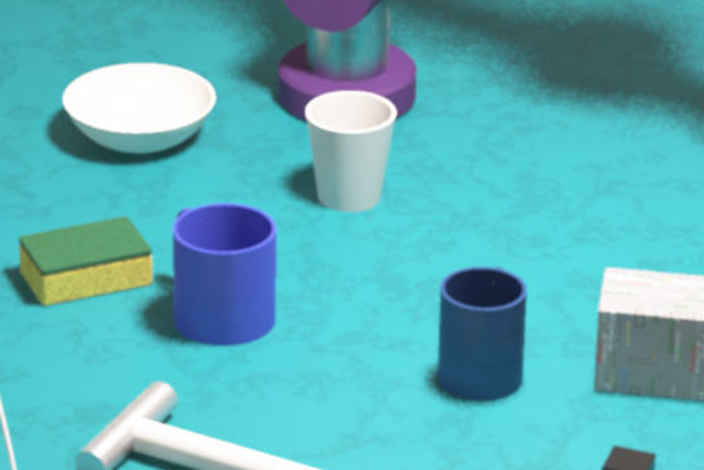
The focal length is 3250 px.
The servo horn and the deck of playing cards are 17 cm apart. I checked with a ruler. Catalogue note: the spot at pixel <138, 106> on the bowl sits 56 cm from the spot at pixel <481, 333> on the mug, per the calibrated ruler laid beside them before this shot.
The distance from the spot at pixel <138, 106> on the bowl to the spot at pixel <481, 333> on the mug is 56 cm.
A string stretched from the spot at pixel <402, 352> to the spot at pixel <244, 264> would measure 15 cm.
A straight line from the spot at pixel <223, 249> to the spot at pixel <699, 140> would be 50 cm long.
